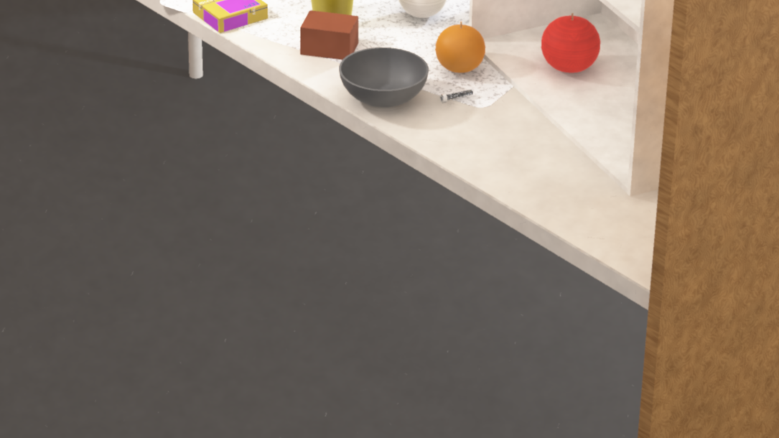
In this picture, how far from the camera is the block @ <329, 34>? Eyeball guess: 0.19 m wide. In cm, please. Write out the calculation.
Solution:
Real size ≈ 8.1 cm
Endpoints: (300, 31), (357, 38)
Size in the image = √((357 - 300)² + (38 - 31)²) = 57 px
Focal length ≈ 2420 px
Distance from the camera = focal length · real size / size in the image = 2420 · 8.1 / 57 = 343.9 cm
